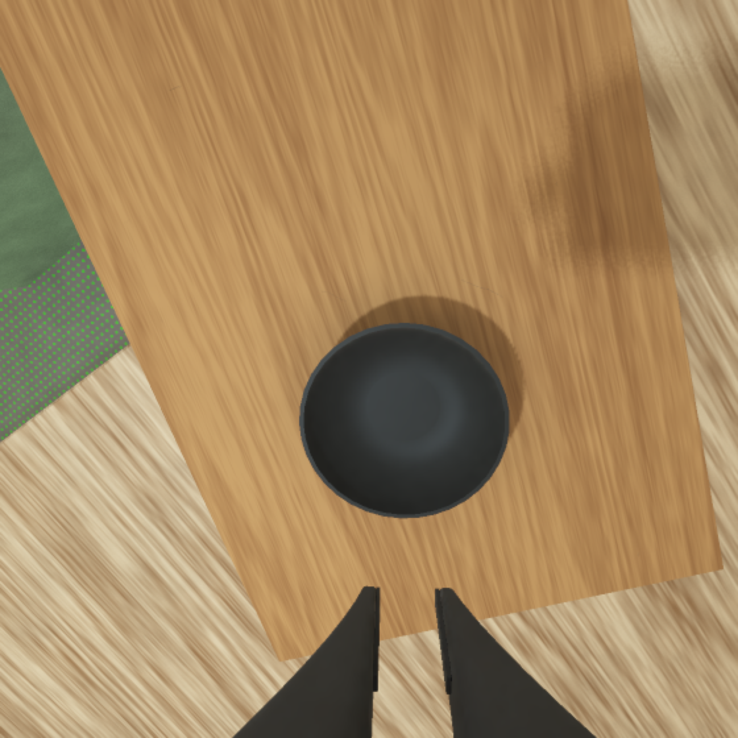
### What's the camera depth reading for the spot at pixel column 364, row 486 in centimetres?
The spot at pixel column 364, row 486 is at a depth of 34.4 cm.

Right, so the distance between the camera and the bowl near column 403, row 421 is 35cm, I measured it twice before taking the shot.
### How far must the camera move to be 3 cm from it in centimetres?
Going by the figure you gave, it's 32 cm.

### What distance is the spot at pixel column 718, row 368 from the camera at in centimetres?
The spot at pixel column 718, row 368 has a depth from the camera of 32.8 cm.

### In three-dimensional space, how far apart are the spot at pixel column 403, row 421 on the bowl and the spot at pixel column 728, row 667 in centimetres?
The straight-line distance between the spot at pixel column 403, row 421 on the bowl and the spot at pixel column 728, row 667 is 35.1 cm.

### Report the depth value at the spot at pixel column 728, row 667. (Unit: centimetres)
The spot at pixel column 728, row 667 is at a depth of 39.5 cm.

